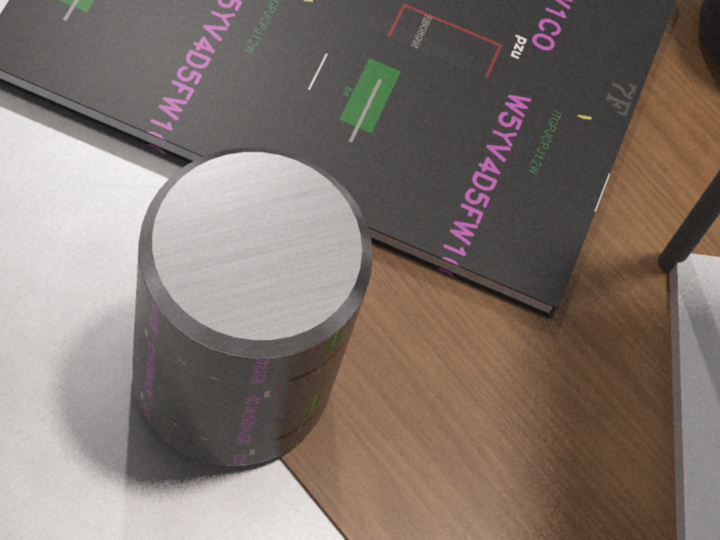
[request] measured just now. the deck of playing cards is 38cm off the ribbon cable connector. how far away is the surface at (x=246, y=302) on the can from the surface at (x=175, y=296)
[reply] Roughly 2.2cm in a straight line.
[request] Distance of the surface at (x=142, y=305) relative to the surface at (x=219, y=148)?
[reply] Around 13.1cm, point to point.
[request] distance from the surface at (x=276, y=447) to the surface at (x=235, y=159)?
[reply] I get 11.6cm.
